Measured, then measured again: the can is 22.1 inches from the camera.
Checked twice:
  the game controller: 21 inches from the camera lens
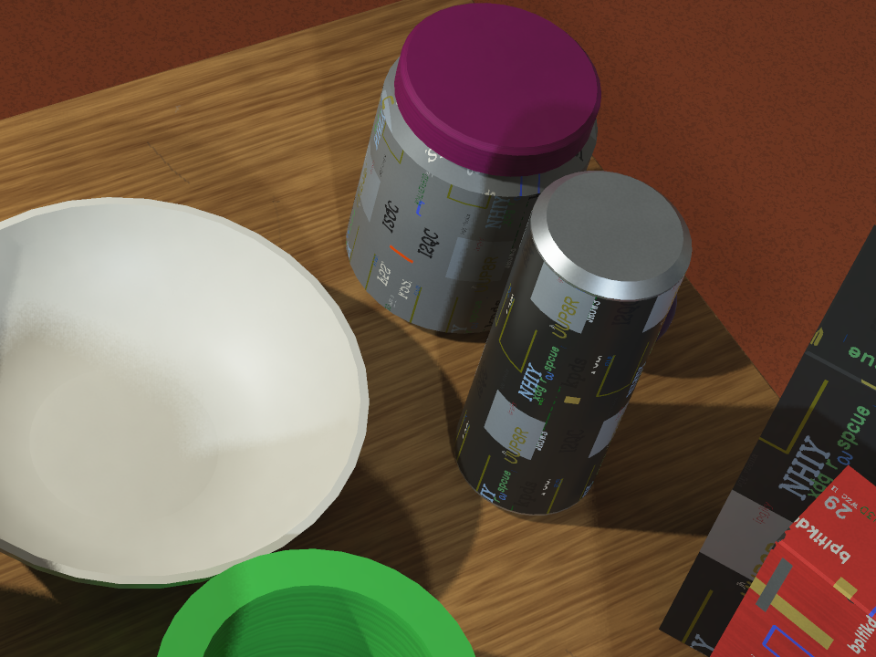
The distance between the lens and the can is 22.1 inches.
